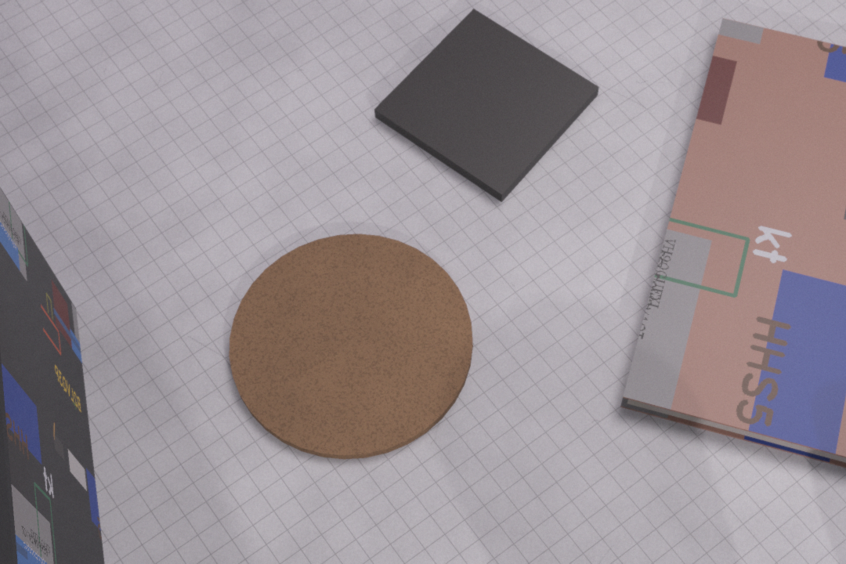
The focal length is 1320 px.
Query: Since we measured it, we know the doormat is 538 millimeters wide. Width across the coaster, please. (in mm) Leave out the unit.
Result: 85
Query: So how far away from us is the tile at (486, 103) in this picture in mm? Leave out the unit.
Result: 509
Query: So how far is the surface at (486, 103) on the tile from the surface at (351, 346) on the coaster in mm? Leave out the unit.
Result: 113
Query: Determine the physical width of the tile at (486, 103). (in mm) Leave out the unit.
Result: 63
